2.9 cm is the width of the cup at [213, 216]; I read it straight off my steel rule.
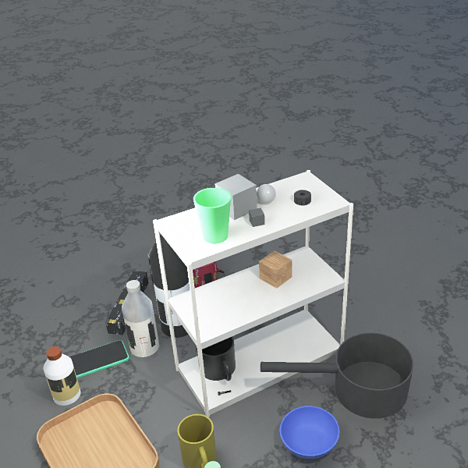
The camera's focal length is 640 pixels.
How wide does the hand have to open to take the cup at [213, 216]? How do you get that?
Real size = 2.9 cm (from the question)
Answer: 2.9 cm
